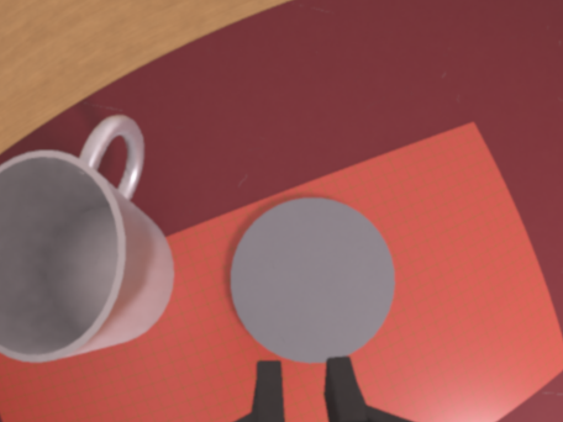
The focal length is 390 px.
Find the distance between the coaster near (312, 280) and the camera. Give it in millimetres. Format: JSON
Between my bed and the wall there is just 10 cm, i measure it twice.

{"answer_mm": 228}

